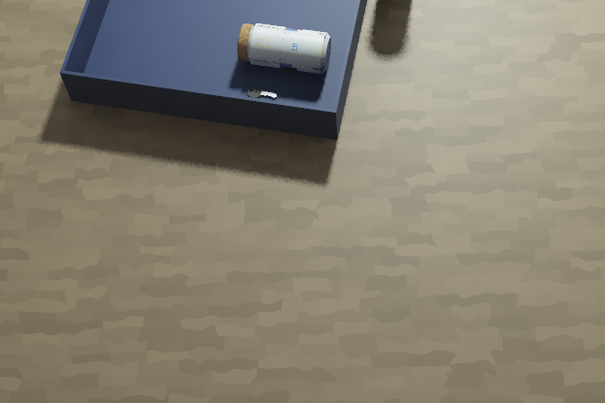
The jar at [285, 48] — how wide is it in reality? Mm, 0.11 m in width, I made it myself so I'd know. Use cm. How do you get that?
Real size ≈ 11.0 cm, as given
No estimate is needed, so the answer is 11.0 cm.
